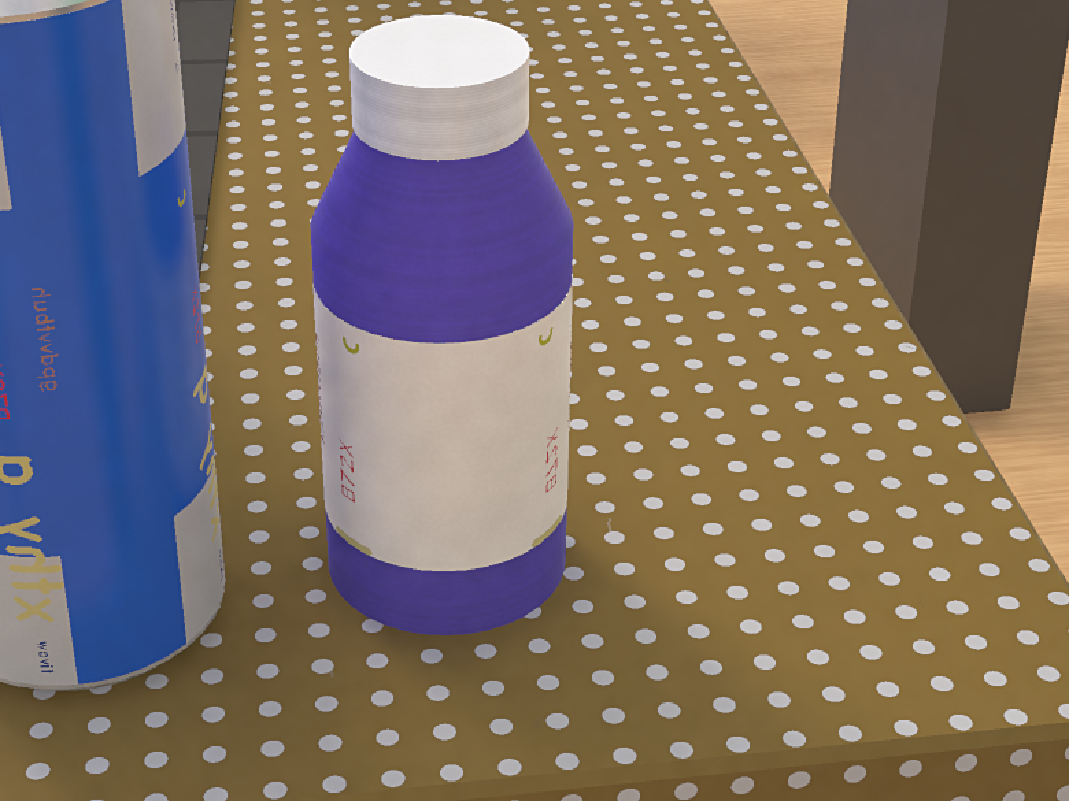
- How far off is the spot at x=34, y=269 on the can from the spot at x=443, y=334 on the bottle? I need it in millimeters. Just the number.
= 69
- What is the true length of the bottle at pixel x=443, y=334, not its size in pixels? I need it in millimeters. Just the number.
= 113
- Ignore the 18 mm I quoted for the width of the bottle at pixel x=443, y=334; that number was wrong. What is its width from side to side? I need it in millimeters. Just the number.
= 44
